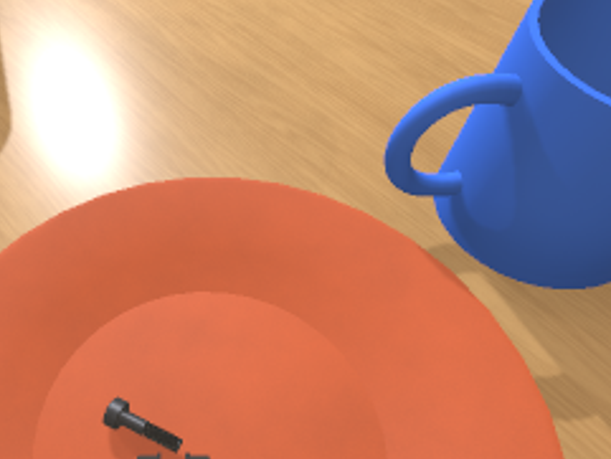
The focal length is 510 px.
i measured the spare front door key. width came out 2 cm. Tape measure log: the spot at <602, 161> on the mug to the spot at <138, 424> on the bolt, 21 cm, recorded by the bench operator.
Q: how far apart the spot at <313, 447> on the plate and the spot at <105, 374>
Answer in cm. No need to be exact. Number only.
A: 10
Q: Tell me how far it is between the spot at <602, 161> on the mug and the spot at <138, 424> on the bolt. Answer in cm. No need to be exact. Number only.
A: 21
